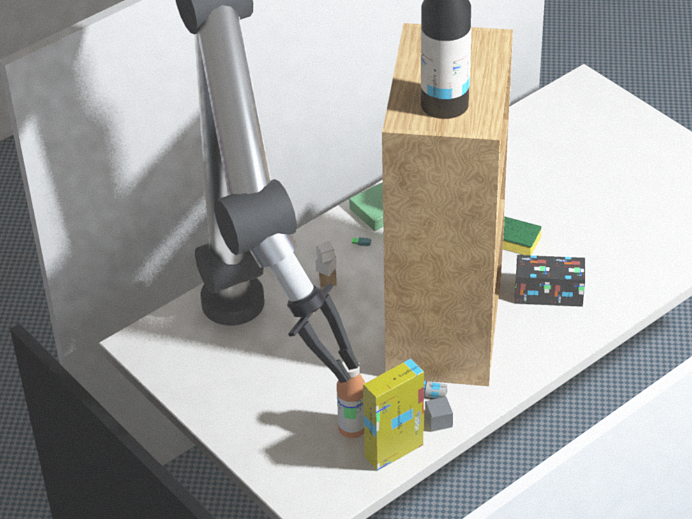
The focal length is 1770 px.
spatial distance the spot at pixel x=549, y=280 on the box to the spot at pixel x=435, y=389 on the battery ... 1 foot
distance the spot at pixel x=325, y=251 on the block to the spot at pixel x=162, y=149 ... 1.2 feet
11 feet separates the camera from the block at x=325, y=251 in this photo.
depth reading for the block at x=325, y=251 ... 11 feet
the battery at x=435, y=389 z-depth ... 10.4 feet
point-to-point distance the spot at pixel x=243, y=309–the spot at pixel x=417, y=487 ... 2.4 feet
